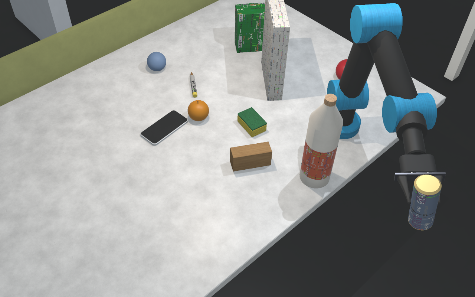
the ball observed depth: 1.765 metres
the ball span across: 0.064 metres
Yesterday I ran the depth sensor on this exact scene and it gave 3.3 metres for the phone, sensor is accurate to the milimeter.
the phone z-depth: 3.3 metres
